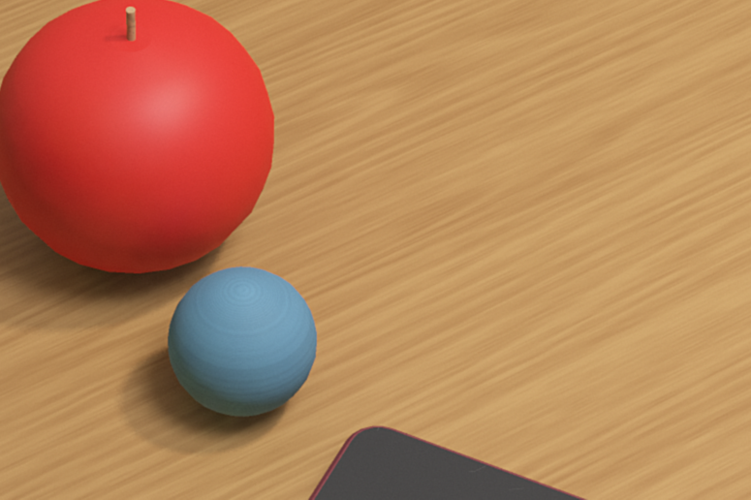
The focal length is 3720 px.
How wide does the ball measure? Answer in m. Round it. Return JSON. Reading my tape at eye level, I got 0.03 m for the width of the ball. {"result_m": 0.03}
